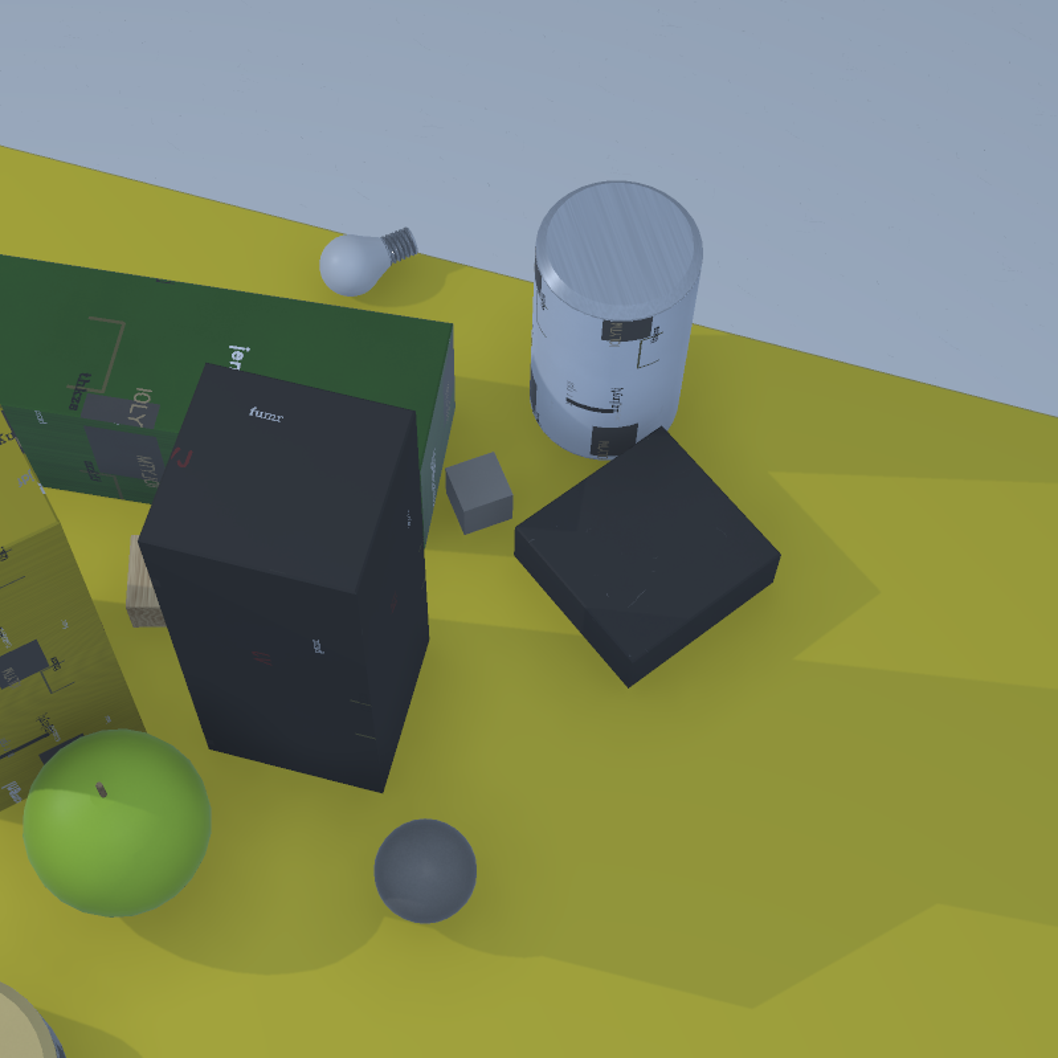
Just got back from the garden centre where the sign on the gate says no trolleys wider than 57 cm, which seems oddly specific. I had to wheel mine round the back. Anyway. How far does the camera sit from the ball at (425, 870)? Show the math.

Physical size ≈ 3.9 cm
Endpoints: (388, 908), (462, 835)
Size in pixels = √((462 − 388)² + (908 − 835)²) = 104 px
Focal length ≈ 2030 px
Depth = focal length × physical size ÷ size in pixels = 2030 × 3.9 ÷ 104 = 76.1 cm
